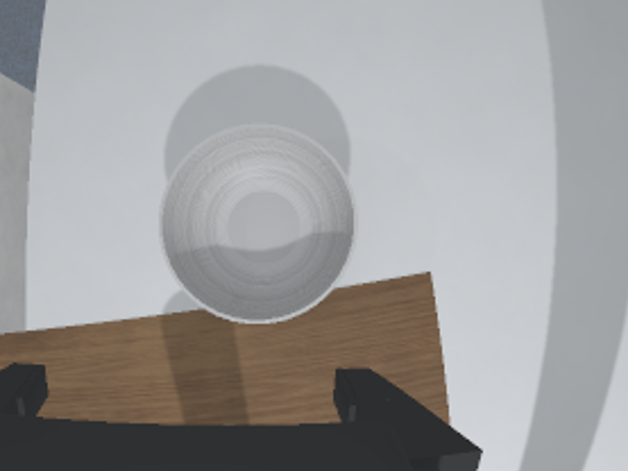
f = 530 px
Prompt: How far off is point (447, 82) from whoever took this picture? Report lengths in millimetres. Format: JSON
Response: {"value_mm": 449}

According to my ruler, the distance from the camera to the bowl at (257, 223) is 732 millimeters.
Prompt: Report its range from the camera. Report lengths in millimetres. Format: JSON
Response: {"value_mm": 732}

